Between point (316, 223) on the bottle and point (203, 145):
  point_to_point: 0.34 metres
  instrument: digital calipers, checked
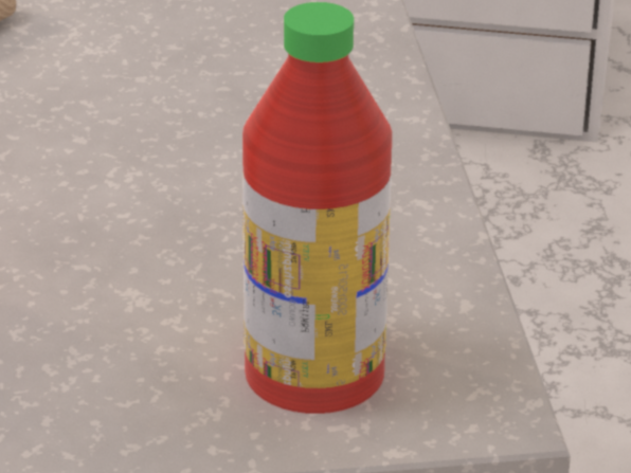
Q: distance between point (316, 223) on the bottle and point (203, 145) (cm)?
34 cm

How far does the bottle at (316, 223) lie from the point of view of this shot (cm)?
It's 123.7 cm away.

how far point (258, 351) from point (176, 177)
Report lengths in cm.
25.5 cm

